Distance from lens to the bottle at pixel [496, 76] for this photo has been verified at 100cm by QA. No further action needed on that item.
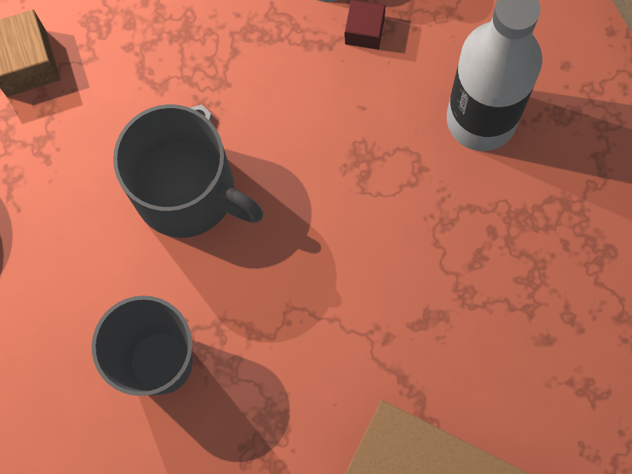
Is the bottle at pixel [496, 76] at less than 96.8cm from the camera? nope
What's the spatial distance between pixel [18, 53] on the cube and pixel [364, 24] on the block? approximately 30.9cm
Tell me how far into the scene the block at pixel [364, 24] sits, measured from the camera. approximately 116cm
